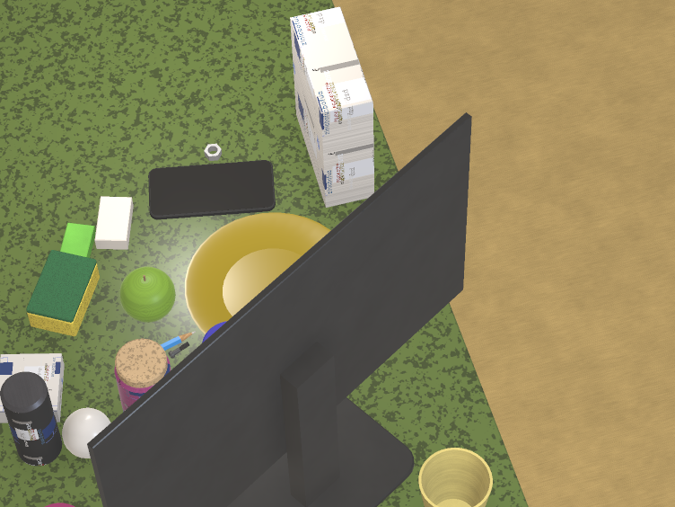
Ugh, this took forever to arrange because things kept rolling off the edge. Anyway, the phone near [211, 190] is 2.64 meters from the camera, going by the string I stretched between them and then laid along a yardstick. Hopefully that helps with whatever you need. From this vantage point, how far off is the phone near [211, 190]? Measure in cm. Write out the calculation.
Depth ≈ 264.0 cm, as given
Answer: 264.0 cm
